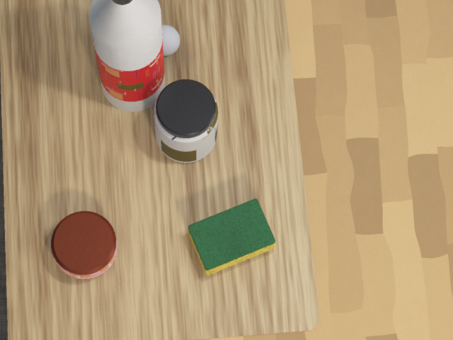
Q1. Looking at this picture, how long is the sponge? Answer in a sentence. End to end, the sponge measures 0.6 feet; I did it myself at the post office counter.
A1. The overall length of the sponge works out to 0.6 feet.

